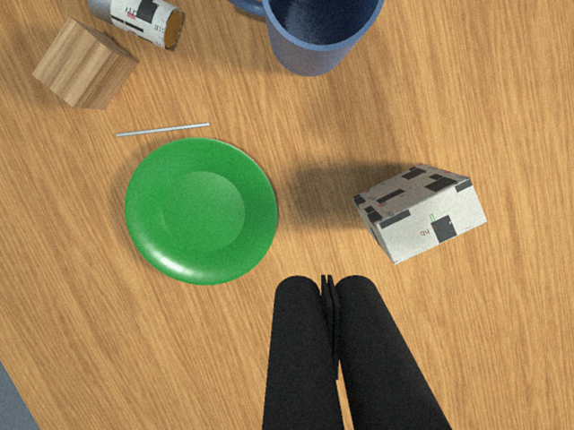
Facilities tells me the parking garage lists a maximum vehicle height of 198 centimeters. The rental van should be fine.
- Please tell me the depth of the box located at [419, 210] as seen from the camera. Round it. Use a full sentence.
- The distance from the camera to the box located at [419, 210] is 25 centimeters.
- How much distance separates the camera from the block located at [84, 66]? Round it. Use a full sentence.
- The block located at [84, 66] is at a depth of 27 centimeters.
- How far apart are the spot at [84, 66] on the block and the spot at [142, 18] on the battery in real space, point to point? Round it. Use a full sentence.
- The segment joining the spot at [84, 66] on the block and the spot at [142, 18] on the battery has a length of 6 centimeters.
